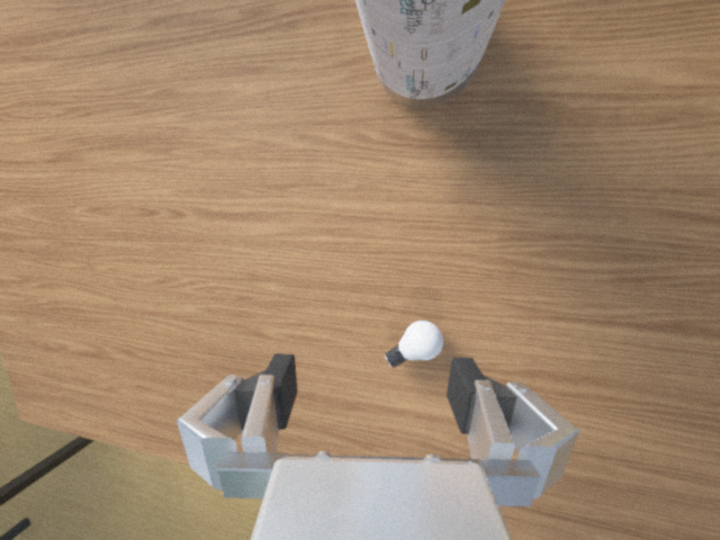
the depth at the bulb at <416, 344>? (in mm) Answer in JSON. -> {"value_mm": 178}
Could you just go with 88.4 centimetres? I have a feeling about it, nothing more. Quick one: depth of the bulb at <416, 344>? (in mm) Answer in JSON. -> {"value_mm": 178}
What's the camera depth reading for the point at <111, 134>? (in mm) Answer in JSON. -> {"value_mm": 227}
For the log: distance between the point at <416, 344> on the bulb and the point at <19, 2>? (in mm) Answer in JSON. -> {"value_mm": 433}
